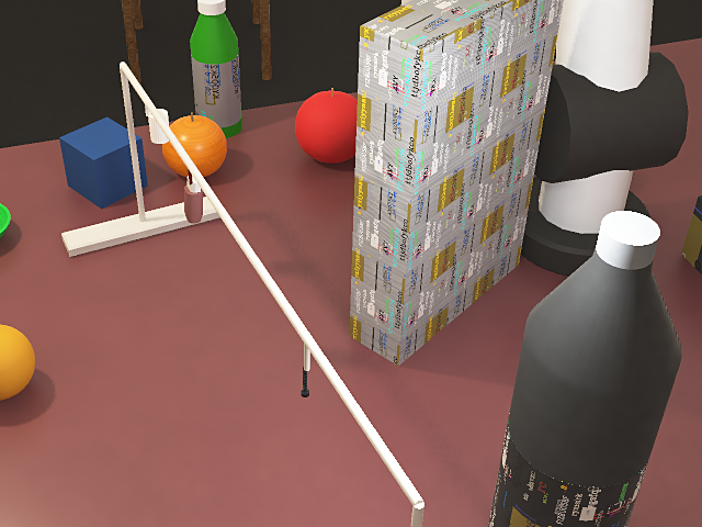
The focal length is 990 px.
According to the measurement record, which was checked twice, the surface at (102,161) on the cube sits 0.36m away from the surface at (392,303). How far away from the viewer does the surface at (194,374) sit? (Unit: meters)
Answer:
0.84m
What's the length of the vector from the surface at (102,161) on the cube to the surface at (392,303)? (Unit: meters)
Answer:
0.36m
